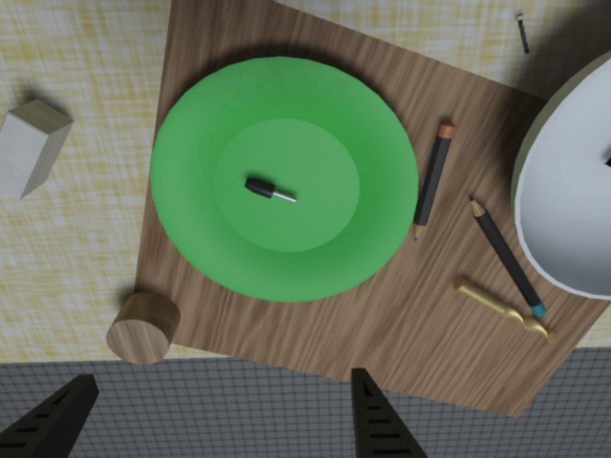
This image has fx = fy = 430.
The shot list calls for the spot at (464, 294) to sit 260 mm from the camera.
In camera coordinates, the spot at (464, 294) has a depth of 347 mm.
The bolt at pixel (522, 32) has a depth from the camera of 257 mm.
